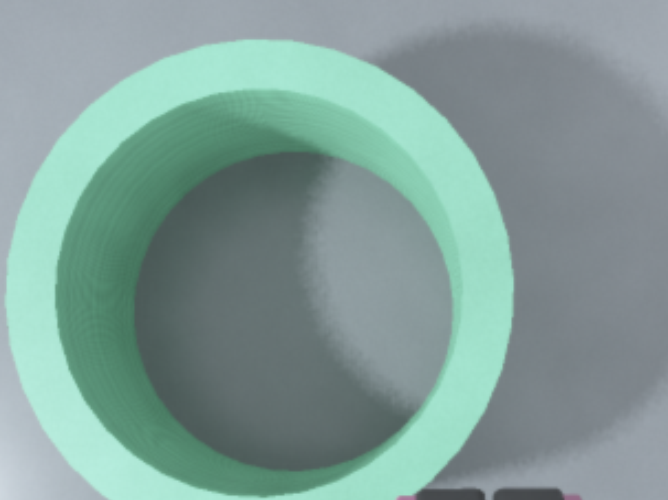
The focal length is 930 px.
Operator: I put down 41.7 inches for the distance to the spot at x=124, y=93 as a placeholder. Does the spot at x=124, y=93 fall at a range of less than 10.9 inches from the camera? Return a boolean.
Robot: true
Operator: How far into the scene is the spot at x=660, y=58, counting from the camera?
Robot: about 8.7 inches
